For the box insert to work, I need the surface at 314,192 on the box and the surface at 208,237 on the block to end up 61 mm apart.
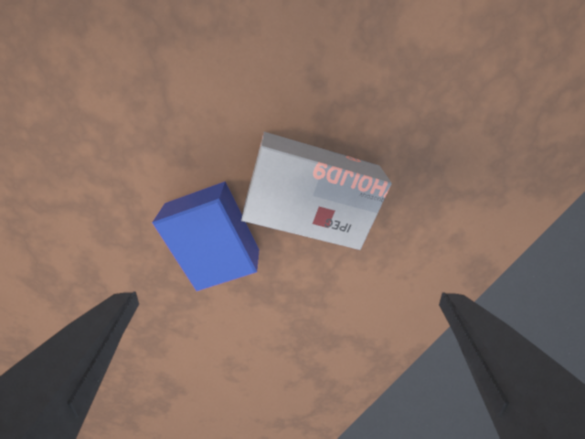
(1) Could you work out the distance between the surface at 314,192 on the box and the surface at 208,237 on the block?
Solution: It comes to 69 mm.
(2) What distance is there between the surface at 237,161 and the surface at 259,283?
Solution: Roughly 96 mm in a straight line.
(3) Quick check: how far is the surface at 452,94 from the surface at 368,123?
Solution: Roughly 50 mm in a straight line.
